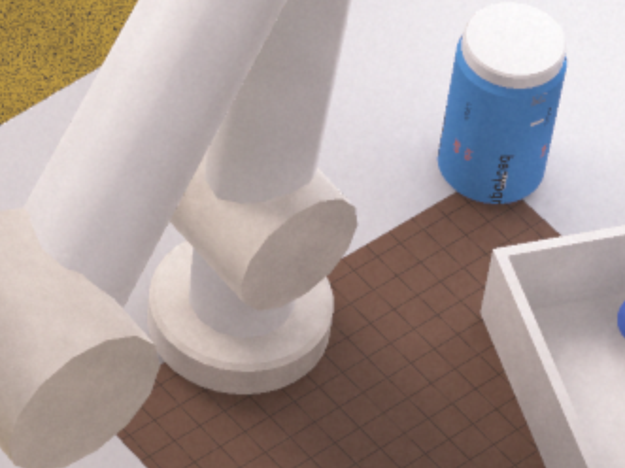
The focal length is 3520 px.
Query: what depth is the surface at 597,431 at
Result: 2.59m.
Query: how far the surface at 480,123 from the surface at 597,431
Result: 0.25m.
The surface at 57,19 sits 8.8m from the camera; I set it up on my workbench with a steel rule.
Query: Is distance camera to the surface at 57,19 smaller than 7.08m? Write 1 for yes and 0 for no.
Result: 0
